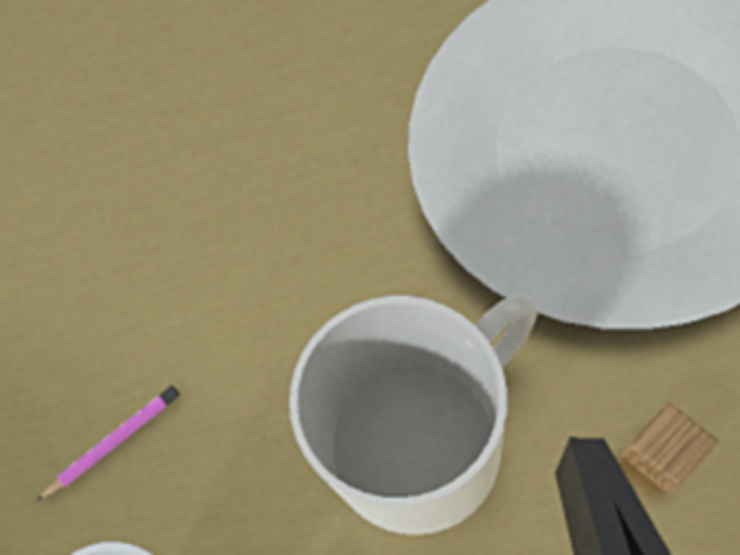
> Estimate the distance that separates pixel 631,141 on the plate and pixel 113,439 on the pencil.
approx. 325 mm
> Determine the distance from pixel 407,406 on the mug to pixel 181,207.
approx. 182 mm
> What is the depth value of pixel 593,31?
approx. 541 mm
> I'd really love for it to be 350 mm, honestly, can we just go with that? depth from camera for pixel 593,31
approx. 541 mm
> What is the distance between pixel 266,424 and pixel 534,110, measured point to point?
approx. 230 mm
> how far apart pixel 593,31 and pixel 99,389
approx. 345 mm
